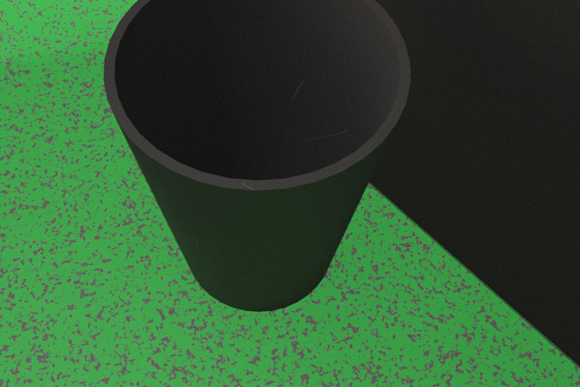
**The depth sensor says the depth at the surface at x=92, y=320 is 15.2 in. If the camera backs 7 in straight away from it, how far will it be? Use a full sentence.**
That would be 22.2 in.

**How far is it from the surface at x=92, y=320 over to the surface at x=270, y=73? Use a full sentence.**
The surface at x=92, y=320 and the surface at x=270, y=73 are 6.4 in apart.

